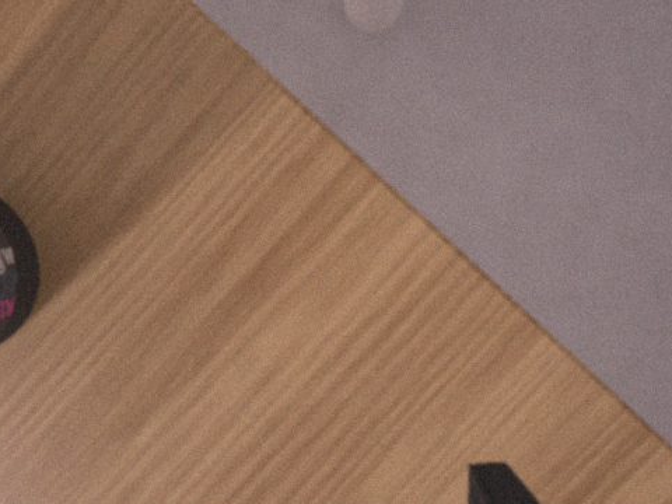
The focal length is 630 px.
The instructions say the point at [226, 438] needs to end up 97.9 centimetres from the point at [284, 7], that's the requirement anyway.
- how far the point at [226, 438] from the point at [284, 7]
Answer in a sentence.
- A straight line from the point at [226, 438] to the point at [284, 7] would be 90.2 centimetres long.
